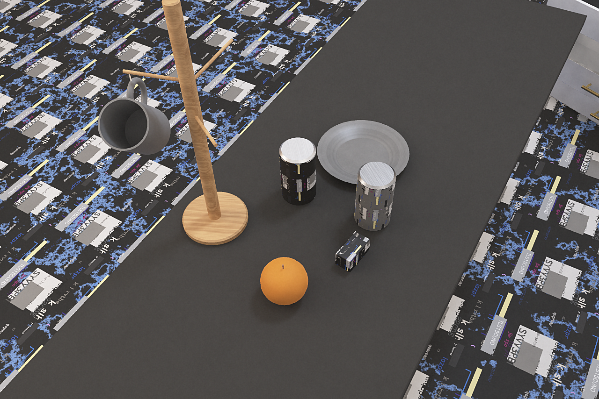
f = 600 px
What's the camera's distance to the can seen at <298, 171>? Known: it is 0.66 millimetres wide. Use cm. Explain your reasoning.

0.66 millimetres can't be right, so I'll go by the picture.
Physical size: about 6.4 cm
Edges: (280, 172), (315, 170)
Apparent size = sqrt((315 - 280)^2 + (172 - 170)^2) = 35 px
Distance = focal length * physical size / apparent size = 600 * 6.4 / 35 = 109.7 cm
